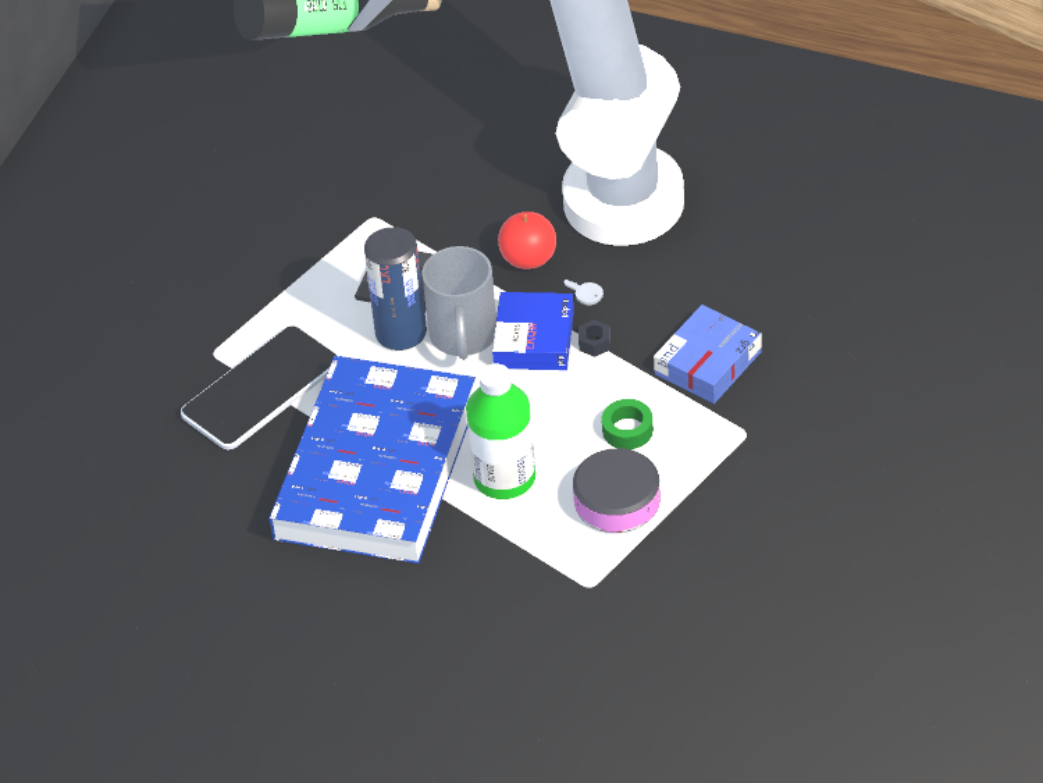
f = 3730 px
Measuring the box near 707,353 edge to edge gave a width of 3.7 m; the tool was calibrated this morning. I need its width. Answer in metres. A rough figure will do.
About 0.1 m, going by the photo. Is 3.7 m a typo?

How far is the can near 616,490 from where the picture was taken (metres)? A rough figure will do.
3.6 m

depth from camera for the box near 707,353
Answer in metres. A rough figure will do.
3.8 m

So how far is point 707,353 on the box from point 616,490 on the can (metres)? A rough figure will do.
0.2 m

